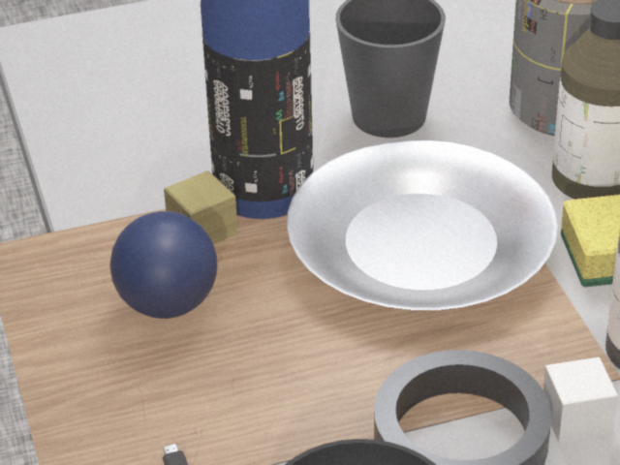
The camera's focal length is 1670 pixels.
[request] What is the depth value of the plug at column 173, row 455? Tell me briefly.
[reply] Somewhere near 950 mm.
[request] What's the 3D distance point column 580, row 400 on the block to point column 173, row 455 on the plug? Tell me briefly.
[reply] About 233 mm.
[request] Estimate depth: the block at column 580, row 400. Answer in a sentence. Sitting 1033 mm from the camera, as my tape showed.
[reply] That's given as 1033 mm.
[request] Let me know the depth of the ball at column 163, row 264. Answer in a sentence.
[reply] That's 1102 mm.
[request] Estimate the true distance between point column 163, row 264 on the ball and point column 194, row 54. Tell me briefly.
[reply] 351 mm
